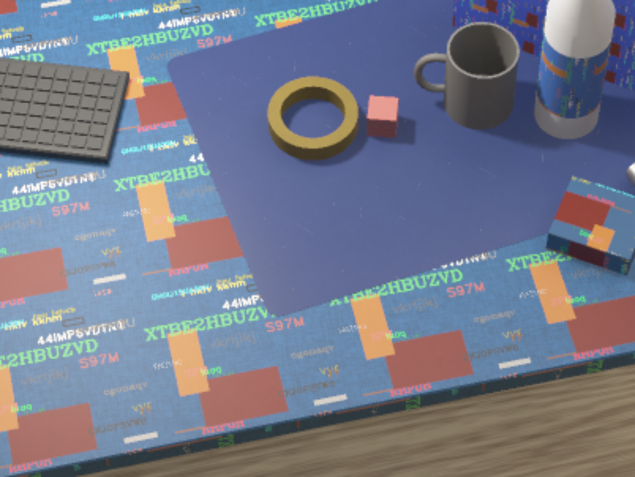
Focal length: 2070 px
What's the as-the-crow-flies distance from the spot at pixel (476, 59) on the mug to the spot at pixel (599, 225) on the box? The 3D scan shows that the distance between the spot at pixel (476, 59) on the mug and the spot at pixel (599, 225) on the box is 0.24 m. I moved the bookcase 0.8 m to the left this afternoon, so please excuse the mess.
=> 0.24 m
